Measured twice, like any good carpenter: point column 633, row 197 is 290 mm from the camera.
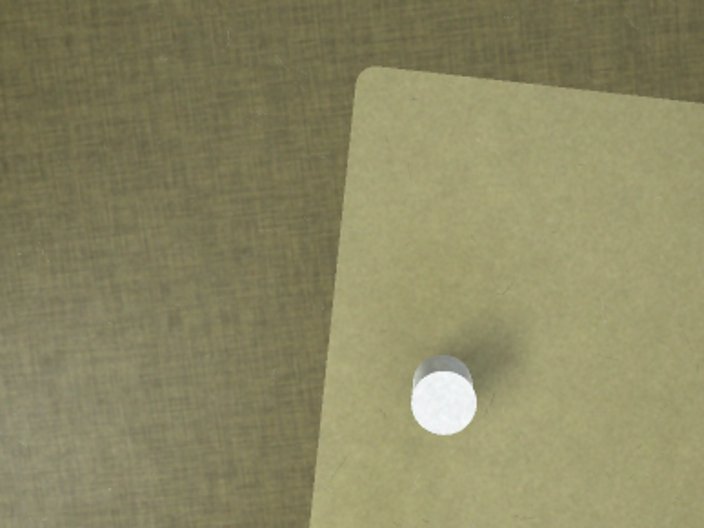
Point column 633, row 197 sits 290 mm from the camera.
